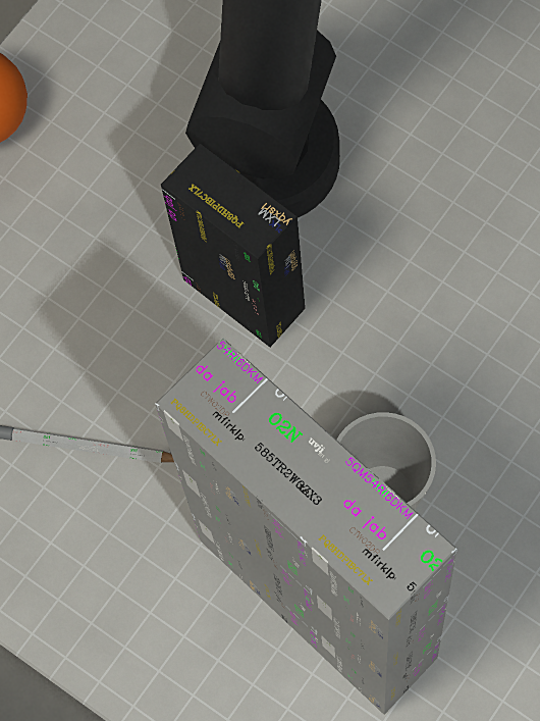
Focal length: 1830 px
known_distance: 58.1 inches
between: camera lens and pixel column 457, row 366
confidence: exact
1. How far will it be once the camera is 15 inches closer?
43.1 inches
